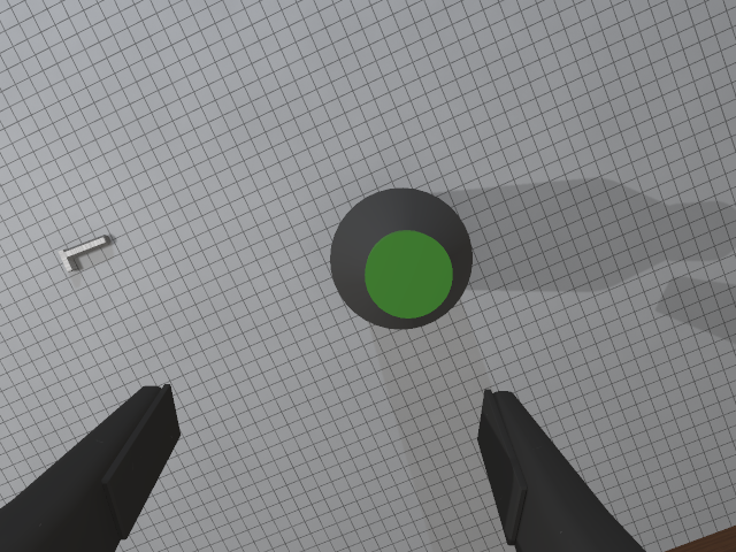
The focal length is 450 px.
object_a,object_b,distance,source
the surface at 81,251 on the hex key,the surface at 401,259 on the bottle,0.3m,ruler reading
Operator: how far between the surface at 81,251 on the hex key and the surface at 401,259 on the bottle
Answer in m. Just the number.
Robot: 0.3
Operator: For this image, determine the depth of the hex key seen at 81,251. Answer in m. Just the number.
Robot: 0.355
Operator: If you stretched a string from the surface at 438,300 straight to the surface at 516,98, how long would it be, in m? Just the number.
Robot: 0.234
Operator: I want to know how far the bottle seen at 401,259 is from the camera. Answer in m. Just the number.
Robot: 0.172
